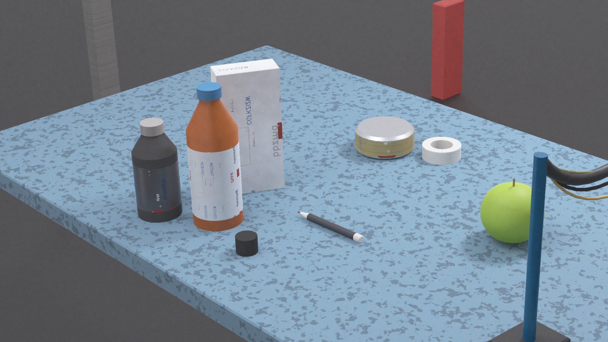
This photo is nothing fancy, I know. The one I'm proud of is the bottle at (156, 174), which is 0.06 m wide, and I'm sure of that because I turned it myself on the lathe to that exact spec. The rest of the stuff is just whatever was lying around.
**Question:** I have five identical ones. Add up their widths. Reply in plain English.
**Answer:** Going by the figure you gave, it's 0.3 m.

